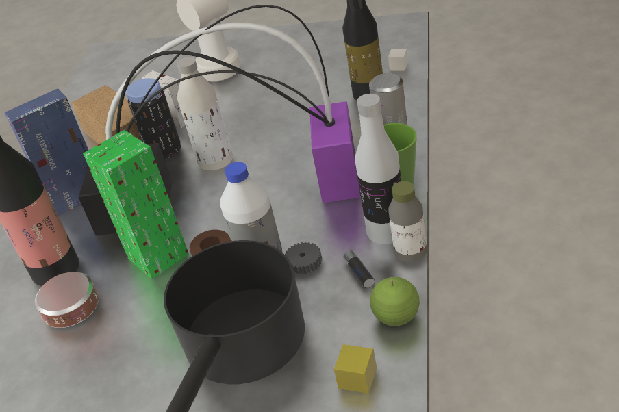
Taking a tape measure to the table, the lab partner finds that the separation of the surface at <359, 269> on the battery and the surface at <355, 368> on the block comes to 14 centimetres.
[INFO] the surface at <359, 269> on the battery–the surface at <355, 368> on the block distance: 14 centimetres
